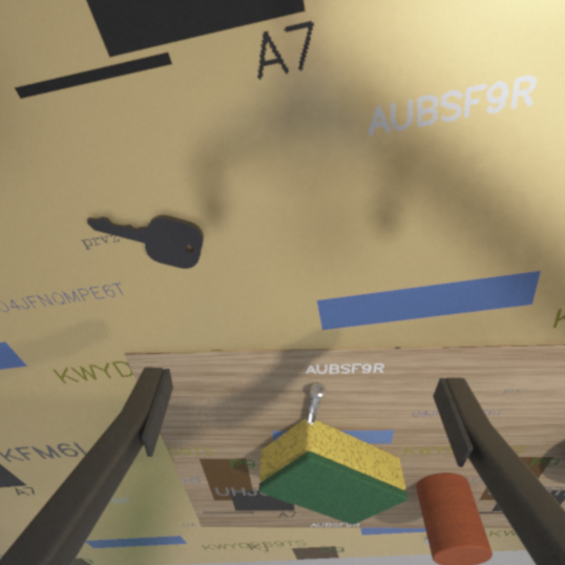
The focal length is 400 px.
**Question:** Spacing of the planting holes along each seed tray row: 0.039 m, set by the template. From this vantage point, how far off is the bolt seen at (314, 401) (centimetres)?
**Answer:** 23.9

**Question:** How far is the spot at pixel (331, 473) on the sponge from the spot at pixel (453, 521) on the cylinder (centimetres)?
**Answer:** 10.5

